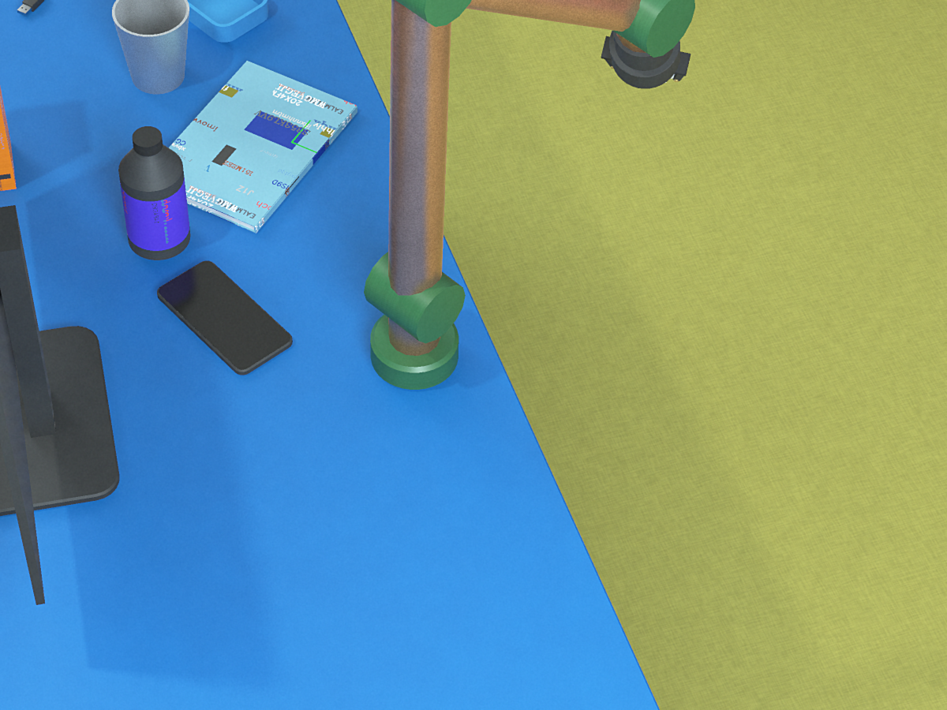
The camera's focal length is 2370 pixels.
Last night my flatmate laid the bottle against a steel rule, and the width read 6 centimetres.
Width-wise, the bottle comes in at 6 centimetres.
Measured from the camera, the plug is 254 centimetres away.
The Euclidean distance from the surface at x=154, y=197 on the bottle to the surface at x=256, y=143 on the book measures 19 centimetres.
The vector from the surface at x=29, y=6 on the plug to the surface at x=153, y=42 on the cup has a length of 22 centimetres.
